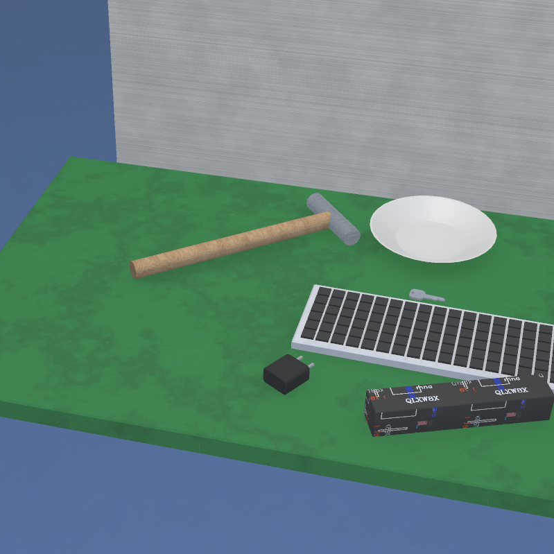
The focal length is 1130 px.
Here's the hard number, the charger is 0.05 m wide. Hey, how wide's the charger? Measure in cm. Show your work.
True span = 5.0 cm (your figure)
There's nothing to calculate: the width is 5.0 cm.
